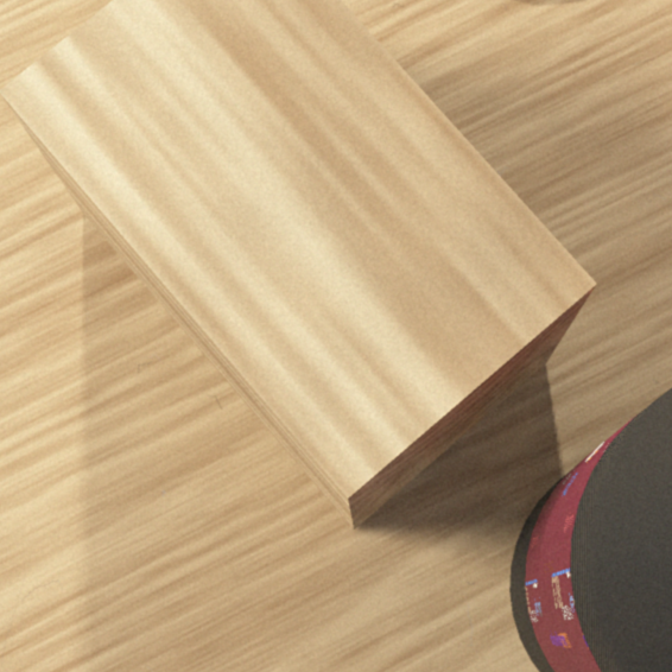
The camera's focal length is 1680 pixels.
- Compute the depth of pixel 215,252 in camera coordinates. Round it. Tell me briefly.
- Pixel 215,252 is at a depth of 29 centimeters.
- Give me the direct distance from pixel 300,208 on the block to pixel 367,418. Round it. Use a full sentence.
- In the real scene, pixel 300,208 on the block and pixel 367,418 are separated by 4 centimeters, point to point.
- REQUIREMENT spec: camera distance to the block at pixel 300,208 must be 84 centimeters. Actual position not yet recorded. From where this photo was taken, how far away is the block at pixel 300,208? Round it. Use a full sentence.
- The distance between the lens and the block at pixel 300,208 is 29 centimeters.
